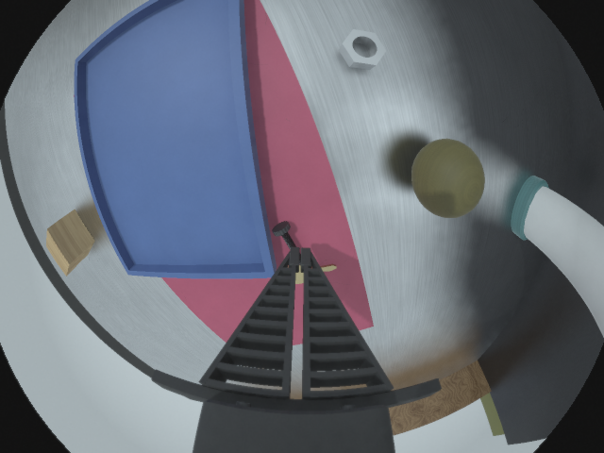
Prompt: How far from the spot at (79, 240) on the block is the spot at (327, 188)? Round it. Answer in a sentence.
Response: A string stretched from the spot at (79, 240) on the block to the spot at (327, 188) would measure 0.31 meters.

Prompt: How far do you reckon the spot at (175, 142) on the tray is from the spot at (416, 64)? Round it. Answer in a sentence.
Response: From the spot at (175, 142) on the tray to the spot at (416, 64) it is 0.19 meters.

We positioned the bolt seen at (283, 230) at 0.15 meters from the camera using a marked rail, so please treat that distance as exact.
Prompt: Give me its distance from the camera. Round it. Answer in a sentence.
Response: The range from the camera to the bolt seen at (283, 230) is 0.15 meters.

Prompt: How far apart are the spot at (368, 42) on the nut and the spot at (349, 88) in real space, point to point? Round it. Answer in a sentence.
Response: The spot at (368, 42) on the nut and the spot at (349, 88) are 0.04 meters apart.

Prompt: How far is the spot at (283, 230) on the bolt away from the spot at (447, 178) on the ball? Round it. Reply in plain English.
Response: Straight-line distance, the spot at (283, 230) on the bolt to the spot at (447, 178) on the ball: 0.12 meters.

